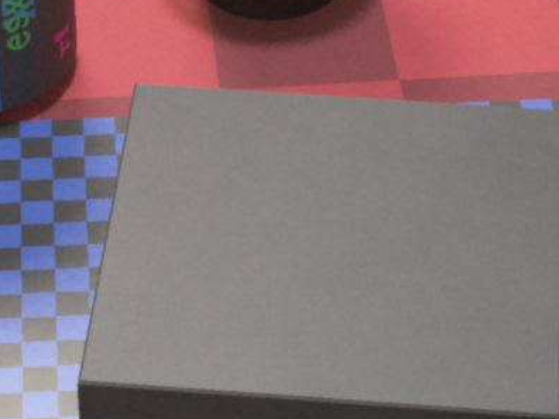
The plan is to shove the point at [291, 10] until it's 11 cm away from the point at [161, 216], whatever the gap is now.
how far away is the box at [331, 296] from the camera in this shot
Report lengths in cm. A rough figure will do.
67 cm
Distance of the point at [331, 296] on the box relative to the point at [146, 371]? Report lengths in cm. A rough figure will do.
6 cm
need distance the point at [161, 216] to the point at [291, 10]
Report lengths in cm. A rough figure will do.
14 cm
